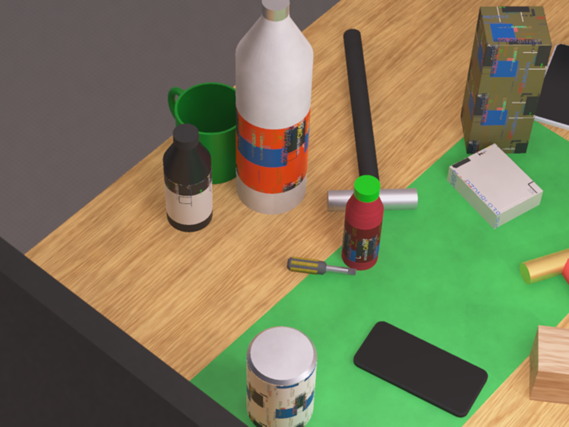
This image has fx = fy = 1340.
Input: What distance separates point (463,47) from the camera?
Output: 1.86 m.
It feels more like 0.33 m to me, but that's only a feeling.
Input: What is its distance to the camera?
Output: 1.86 m.
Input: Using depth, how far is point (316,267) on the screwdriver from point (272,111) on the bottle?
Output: 0.2 m.
